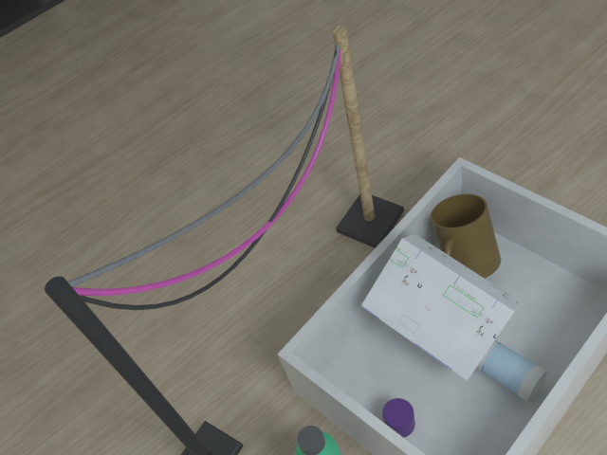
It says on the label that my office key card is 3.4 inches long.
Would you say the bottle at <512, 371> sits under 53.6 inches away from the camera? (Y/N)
Y.
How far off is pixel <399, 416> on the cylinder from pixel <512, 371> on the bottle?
Around 6.2 inches.
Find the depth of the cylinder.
Around 34.4 inches.
